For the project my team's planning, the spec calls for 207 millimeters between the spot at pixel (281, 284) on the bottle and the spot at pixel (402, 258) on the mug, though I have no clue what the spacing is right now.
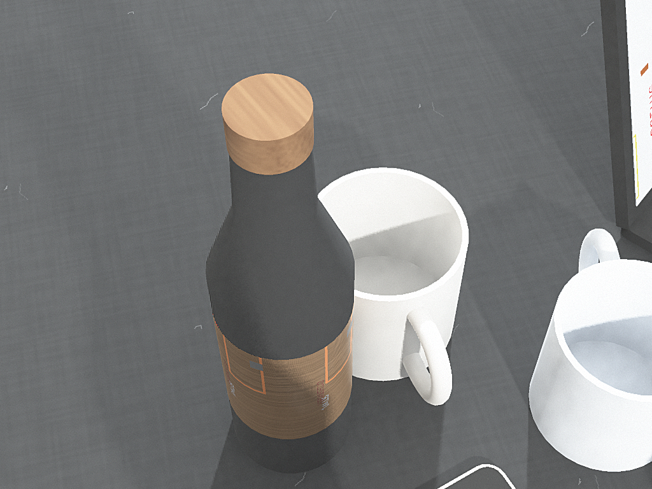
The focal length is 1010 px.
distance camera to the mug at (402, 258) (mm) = 571
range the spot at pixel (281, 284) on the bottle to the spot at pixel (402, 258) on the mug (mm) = 203
